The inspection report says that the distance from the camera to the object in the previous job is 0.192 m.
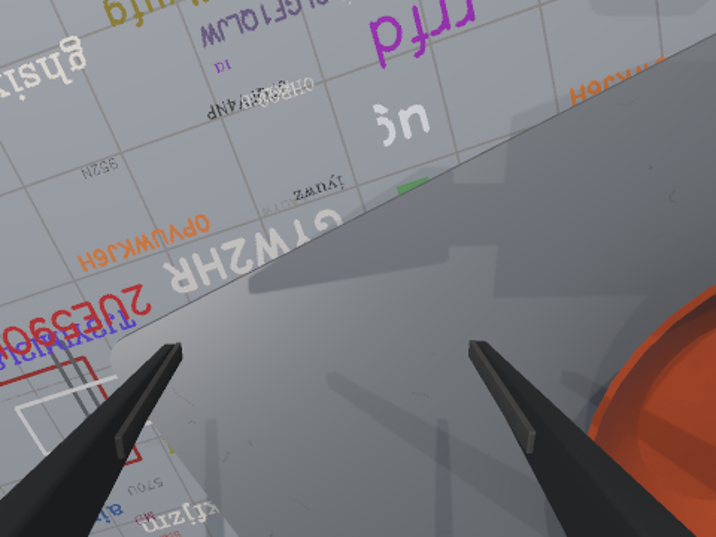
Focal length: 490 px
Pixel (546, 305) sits 0.178 m from the camera.
